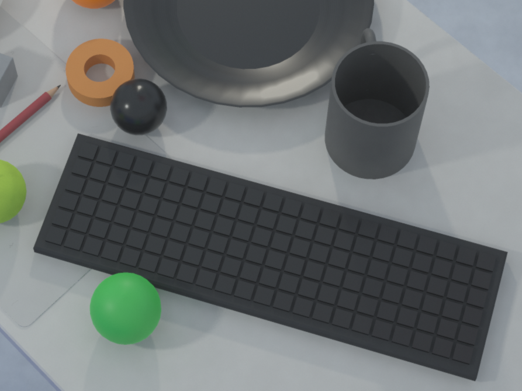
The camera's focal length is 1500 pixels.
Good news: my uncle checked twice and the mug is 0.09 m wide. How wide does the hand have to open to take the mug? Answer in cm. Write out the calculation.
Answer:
True size: about 9.0 cm, as given
There's nothing to calculate: the width is 9.0 cm.
